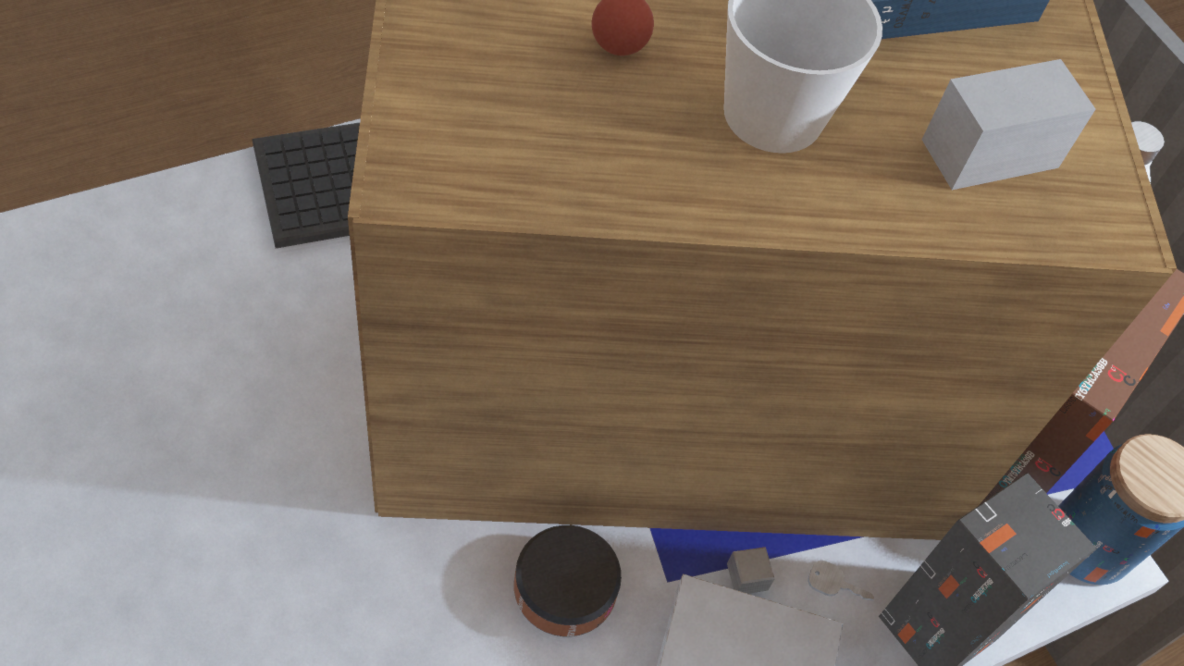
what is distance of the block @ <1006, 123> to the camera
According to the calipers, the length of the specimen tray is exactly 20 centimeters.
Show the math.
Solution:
Real size ≈ 10.0 cm
Opposite edges: (922, 140), (1091, 105)
Size in the image = √((1091 - 922)² + (140 - 105)²) = 173 px
Focal length ≈ 1270 px
Depth = focal length · real size / size in the image = 1270 · 10.0 / 173 = 73.4 cm
